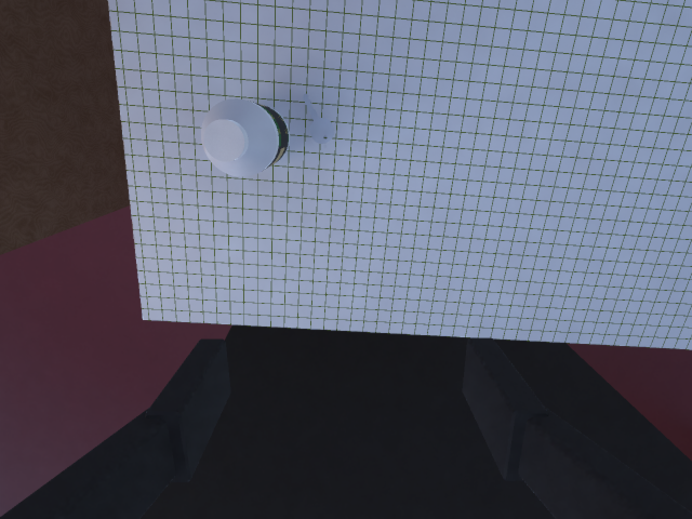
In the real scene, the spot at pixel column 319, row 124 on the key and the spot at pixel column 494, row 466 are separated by 62.1cm, point to point.
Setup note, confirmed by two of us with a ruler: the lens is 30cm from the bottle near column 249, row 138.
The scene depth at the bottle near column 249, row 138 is 30cm.
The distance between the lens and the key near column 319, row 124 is 41.9cm.
